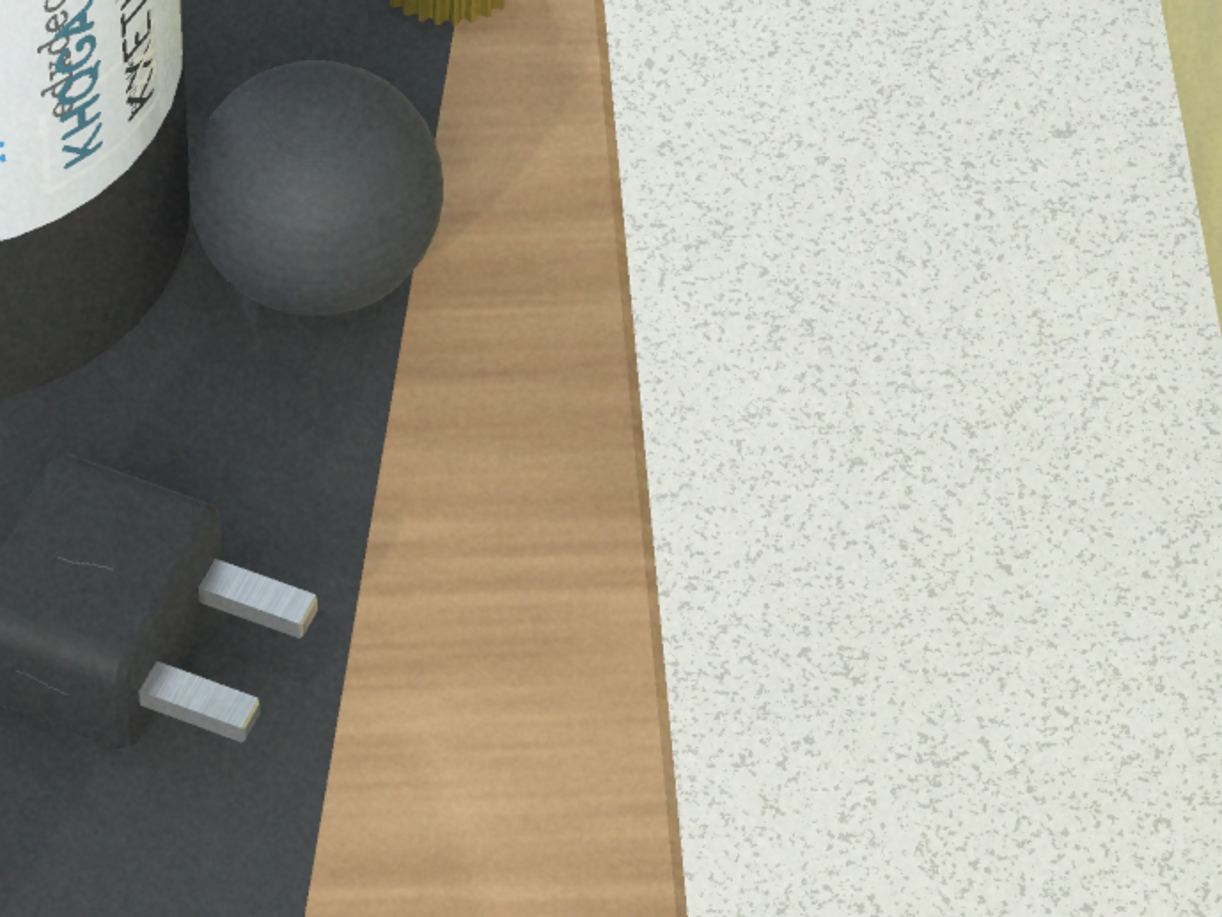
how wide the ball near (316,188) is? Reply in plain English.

It measures about 1.6 in.

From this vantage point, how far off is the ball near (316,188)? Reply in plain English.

It's about 31.5 in away.

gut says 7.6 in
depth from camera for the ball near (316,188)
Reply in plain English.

Maybe 31.5 in.

